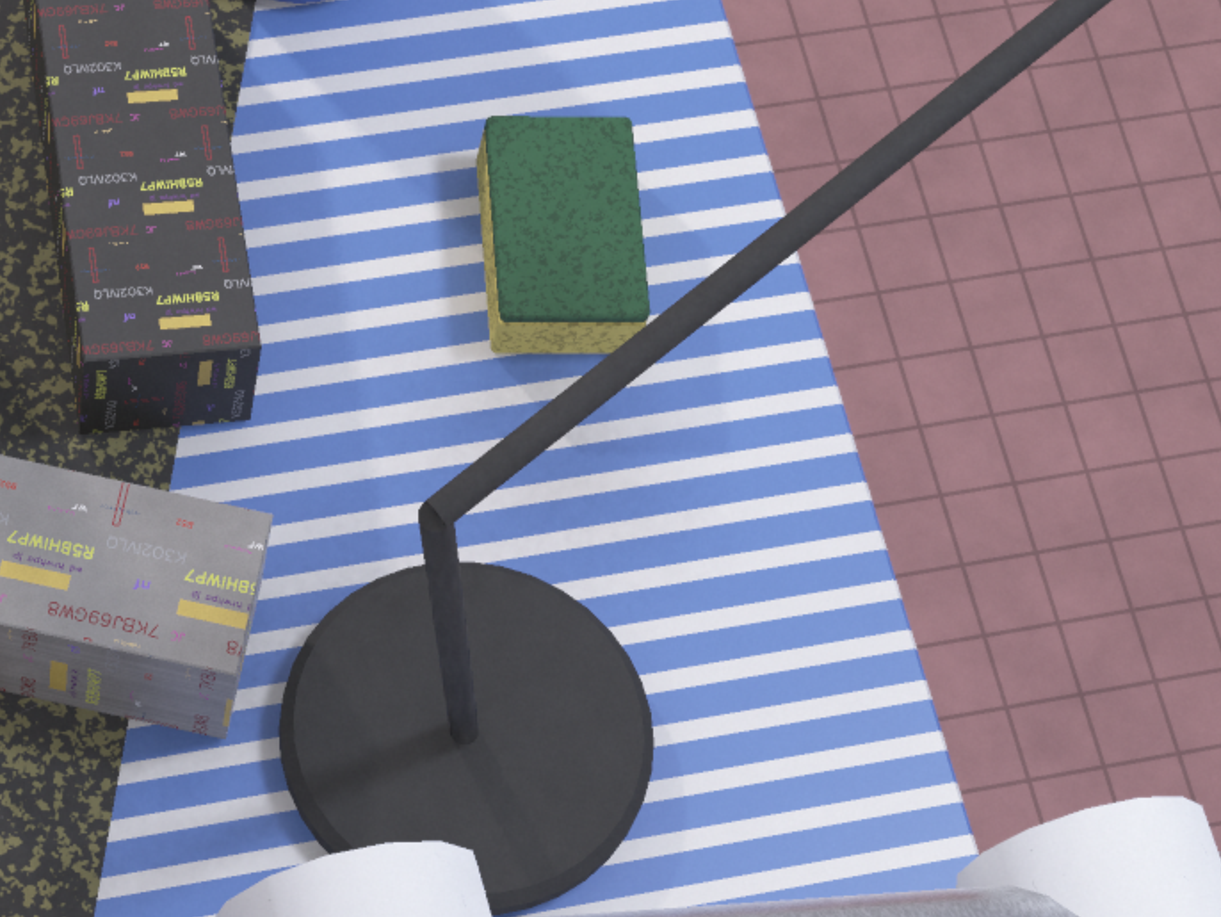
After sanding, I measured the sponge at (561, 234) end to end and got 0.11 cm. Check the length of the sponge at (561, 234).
About 0.11 metres, going by the photo. Is 0.11 cm a typo?

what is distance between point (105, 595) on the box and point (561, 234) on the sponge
about 0.28 metres

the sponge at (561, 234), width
about 0.07 metres

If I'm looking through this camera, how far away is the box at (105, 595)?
about 1.44 metres

